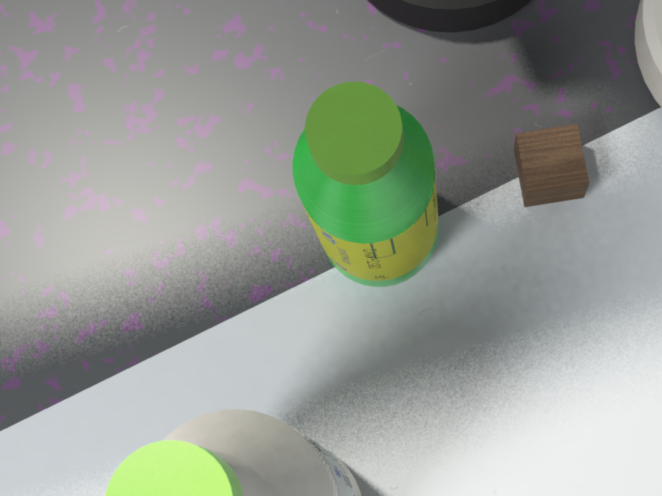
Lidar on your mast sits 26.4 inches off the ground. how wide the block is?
1 inch

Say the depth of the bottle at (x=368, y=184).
17.4 inches

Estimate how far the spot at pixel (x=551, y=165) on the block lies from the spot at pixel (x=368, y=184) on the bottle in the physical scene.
5 inches

